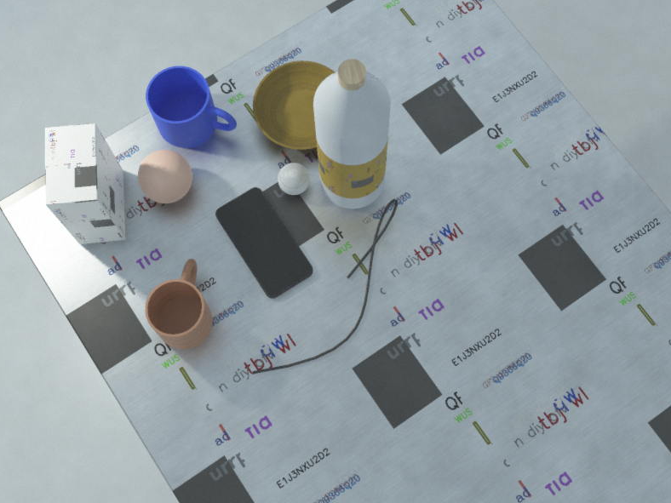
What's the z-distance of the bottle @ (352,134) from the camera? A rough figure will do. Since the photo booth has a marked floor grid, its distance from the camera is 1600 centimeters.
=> That 1600 centimeters doesn't fit this picture. I'd estimate 111 centimeters.
